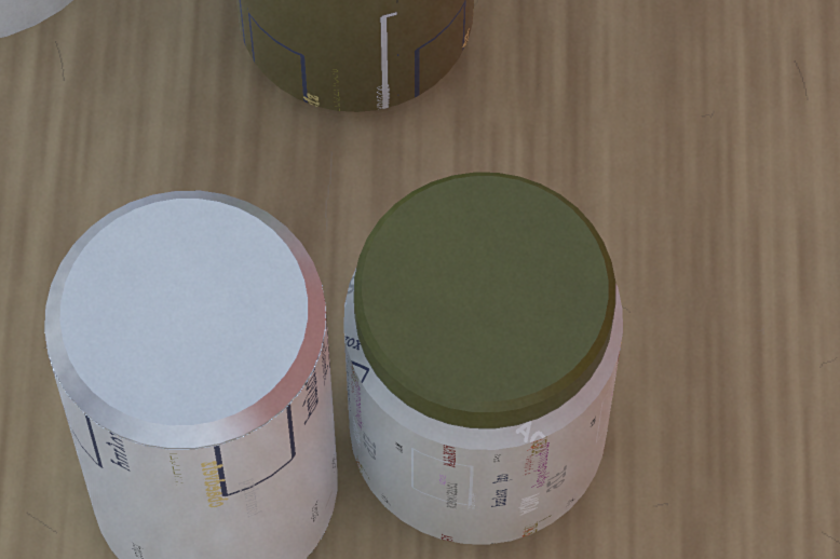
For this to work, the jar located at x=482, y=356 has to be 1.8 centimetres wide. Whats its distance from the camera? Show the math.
True size ≈ 6.8 cm
Edges: (346, 358), (618, 358)
Apparent size = 618 - 346 = 272 px
Focal length ≈ 3000 px
Distance from the camera = focal length * true size / apparent size = 3000 * 6.8 / 272 = 75.0 cm
